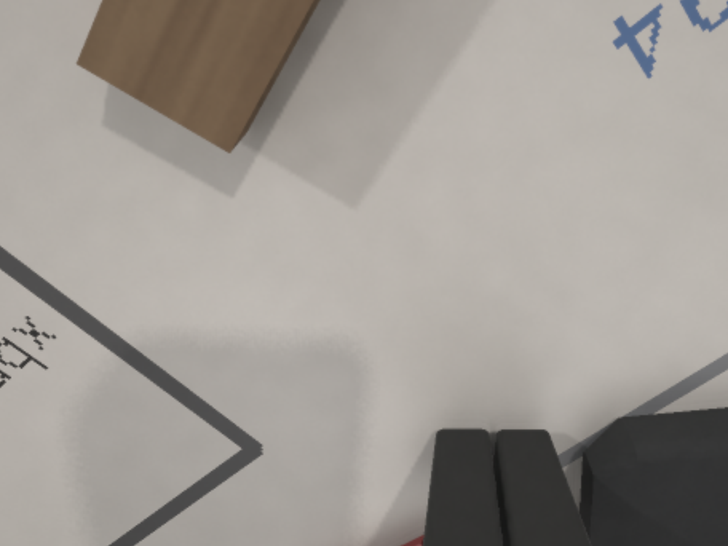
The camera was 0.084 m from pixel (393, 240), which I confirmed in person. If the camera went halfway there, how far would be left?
That would be 0.042 m.
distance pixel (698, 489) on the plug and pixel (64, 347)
It comes to 0.099 m.
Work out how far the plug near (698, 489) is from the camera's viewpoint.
It's 0.091 m away.
